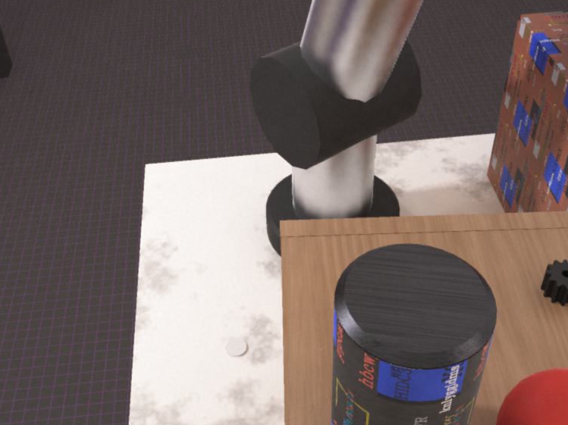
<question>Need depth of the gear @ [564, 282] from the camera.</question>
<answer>44.2 cm</answer>
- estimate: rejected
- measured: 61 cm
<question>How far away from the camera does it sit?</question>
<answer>61 cm</answer>
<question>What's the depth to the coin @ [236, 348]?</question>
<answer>91 cm</answer>
